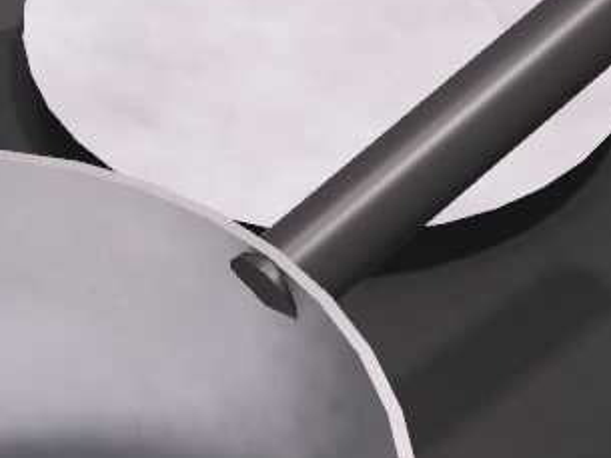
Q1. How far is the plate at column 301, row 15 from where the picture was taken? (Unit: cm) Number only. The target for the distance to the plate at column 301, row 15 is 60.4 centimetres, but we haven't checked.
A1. 74.6

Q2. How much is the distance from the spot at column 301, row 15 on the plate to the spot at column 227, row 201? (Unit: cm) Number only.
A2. 9.9

